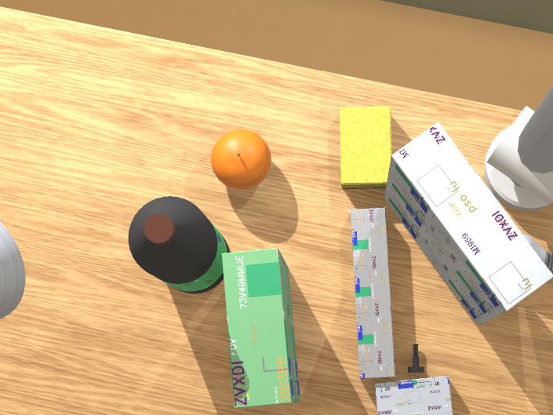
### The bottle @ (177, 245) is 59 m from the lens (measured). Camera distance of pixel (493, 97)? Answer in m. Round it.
Approximately 2.4 m.

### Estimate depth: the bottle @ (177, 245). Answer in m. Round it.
I think there's been a mix-up: it looks like 1.4 m, not 59 m.

